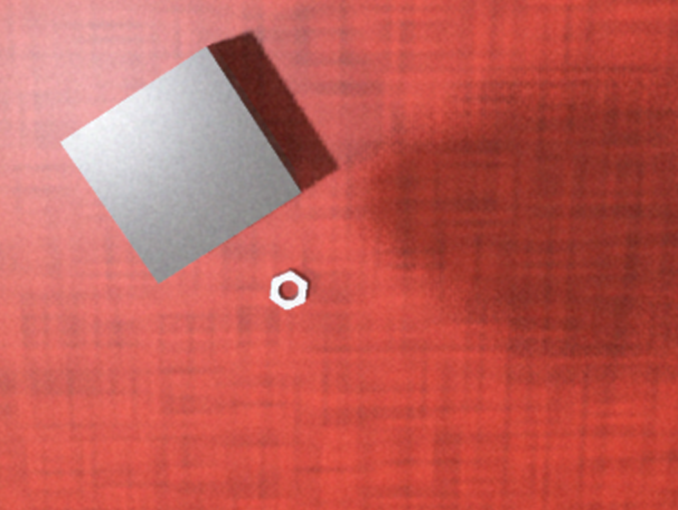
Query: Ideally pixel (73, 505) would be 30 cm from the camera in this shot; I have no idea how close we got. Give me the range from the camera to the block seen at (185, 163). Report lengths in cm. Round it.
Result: 32 cm
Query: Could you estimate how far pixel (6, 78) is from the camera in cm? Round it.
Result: 36 cm
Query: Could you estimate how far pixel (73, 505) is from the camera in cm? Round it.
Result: 40 cm
